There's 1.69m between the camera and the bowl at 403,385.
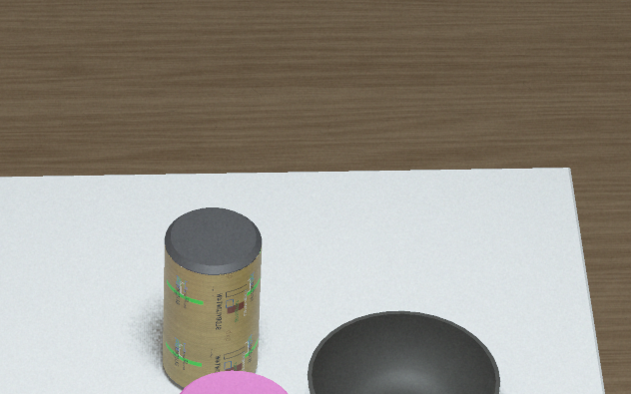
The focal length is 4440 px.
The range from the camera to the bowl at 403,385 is 1.69m.
